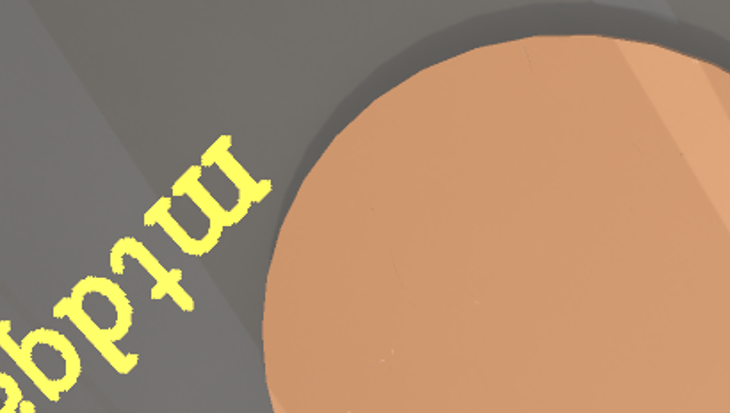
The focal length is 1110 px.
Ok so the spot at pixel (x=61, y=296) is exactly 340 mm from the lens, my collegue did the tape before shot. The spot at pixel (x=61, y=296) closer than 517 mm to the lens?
yep
